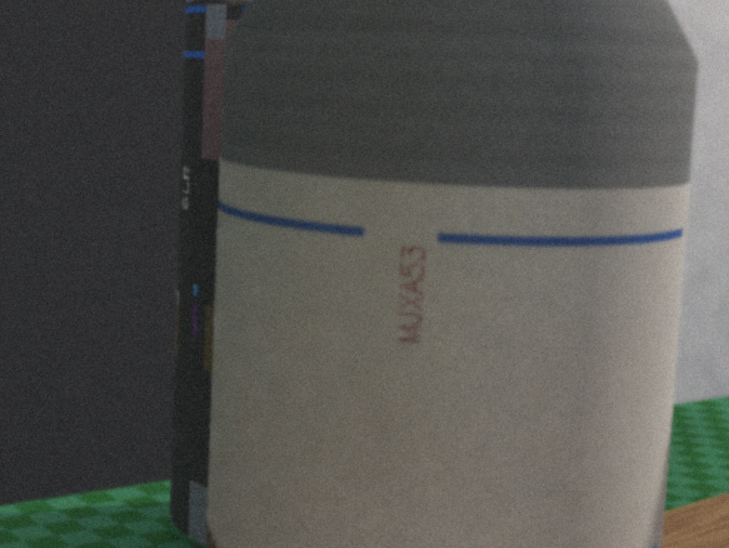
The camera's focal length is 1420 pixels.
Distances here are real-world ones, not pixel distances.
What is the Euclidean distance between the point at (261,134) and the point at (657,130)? 47 mm.
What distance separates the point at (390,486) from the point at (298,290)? 25 mm.
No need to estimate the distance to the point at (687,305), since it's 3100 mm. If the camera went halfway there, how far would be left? 1550 mm.
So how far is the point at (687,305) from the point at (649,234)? 3004 mm.
